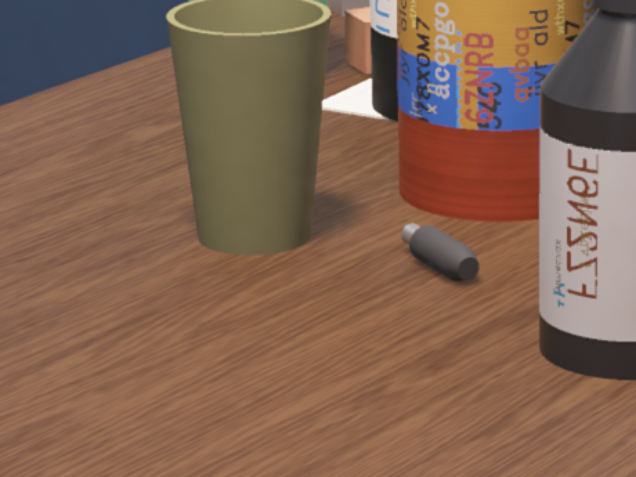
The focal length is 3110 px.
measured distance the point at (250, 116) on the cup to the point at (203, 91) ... 2.1 cm.
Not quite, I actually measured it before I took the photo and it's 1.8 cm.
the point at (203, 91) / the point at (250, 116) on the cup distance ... 1.8 cm.
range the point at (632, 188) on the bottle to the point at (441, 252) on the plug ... 12.1 cm.
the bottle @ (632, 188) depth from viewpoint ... 92.7 cm.
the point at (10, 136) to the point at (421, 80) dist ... 19.2 cm.
